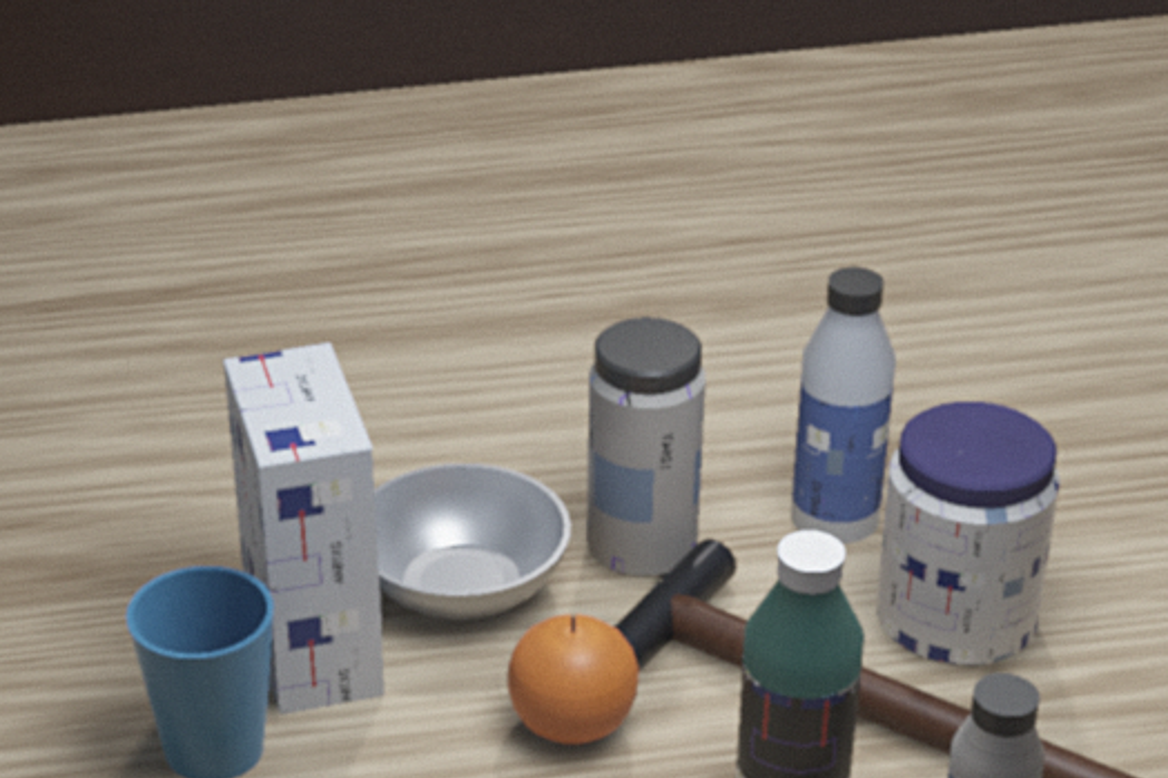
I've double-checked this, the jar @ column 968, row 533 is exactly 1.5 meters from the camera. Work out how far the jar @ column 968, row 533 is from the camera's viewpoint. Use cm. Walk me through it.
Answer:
Depth = 150.0 cm (your figure)
There's nothing to calculate: the depth is 150.0 cm.
